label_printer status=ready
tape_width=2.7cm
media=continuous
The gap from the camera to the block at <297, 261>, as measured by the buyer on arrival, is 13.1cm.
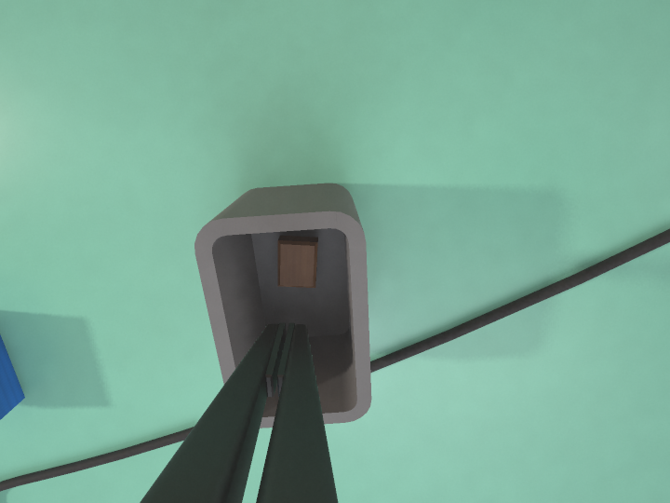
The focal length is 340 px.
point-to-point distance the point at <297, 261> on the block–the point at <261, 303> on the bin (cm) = 2.8
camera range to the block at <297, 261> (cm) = 13.1
